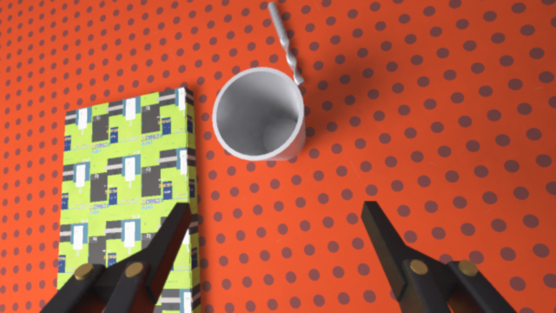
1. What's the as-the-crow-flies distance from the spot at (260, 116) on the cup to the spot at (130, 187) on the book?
From the spot at (260, 116) on the cup to the spot at (130, 187) on the book it is 16.7 cm.
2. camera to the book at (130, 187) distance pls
The book at (130, 187) has a depth from the camera of 26.8 cm.
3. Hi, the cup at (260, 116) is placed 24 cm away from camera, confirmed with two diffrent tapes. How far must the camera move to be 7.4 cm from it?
It works out to 16.6 cm.
